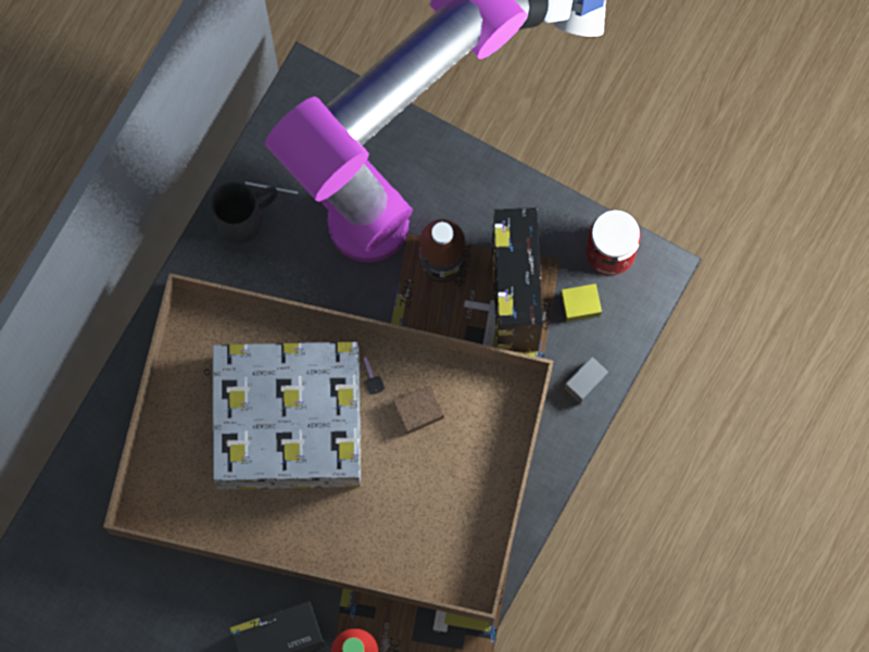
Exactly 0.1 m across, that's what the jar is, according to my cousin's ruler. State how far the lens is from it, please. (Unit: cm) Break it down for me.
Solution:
Physical size ≈ 10.0 cm (from the question)
Edge pixels: (589, 237), (637, 248)
Size in pixels = √((637 - 589)² + (248 - 237)²) = 49 px
Focal length ≈ 2820 px
Distance = focal length · physical size / size in pixels = 2820 · 10.0 / 49 = 575.5 cm
